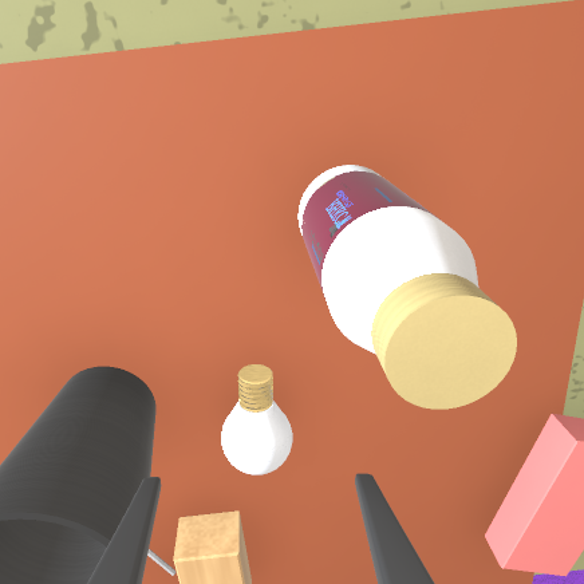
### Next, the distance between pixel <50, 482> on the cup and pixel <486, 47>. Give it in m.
0.23 m

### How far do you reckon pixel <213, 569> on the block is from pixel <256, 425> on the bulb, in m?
0.1 m

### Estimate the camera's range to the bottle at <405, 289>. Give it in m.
0.12 m

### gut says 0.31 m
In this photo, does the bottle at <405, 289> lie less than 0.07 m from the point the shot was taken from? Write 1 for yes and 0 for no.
0

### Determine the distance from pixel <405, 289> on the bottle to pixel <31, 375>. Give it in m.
0.21 m

